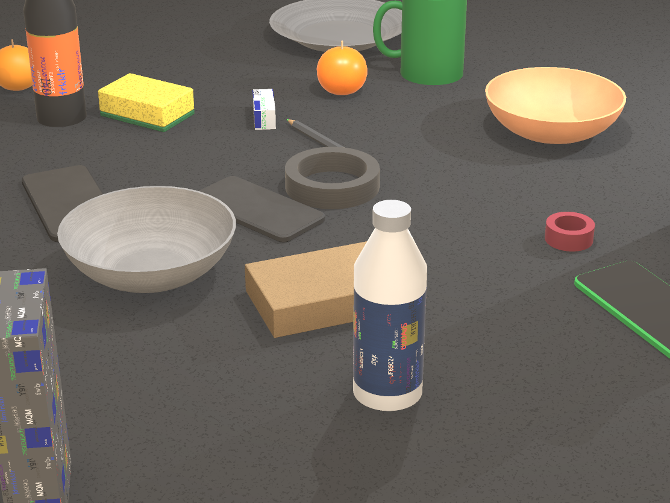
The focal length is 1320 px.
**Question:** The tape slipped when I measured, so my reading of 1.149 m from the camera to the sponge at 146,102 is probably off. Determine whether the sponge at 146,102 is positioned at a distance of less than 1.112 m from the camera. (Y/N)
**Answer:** N.

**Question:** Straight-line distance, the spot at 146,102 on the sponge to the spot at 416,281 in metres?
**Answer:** ~0.629 m.

